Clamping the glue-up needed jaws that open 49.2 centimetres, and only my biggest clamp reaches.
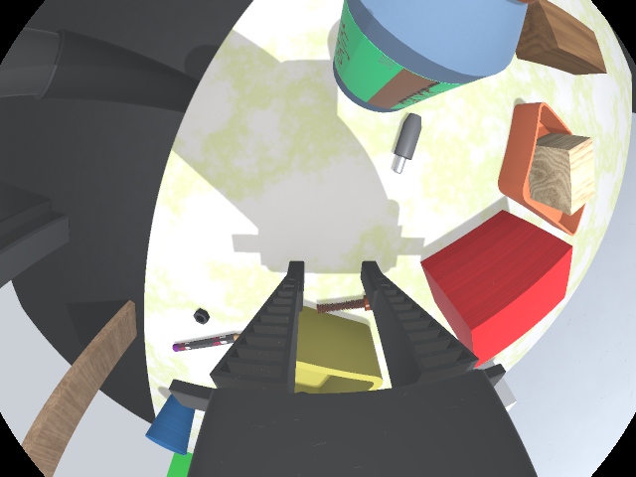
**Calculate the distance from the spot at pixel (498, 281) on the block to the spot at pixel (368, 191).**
10 centimetres

